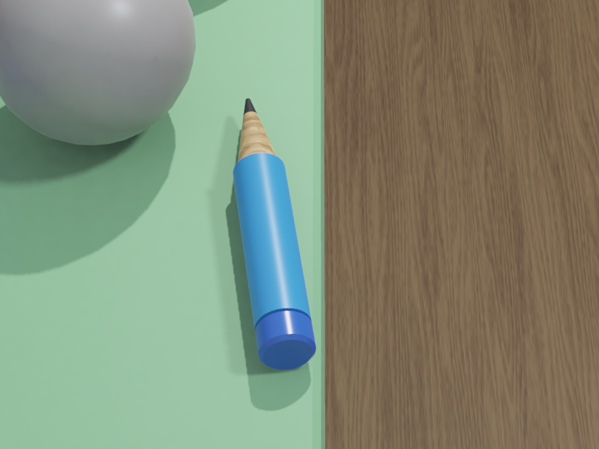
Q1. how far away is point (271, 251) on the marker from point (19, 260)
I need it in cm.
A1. About 6.9 cm.

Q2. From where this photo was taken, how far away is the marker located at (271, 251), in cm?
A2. The camera is 38 cm from the marker located at (271, 251).

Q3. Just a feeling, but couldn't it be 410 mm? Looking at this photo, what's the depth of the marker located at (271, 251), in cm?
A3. Close to 38 cm.

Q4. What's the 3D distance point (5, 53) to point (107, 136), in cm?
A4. 3.4 cm or so.

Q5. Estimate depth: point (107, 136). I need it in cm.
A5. Looks like 40.4 cm.

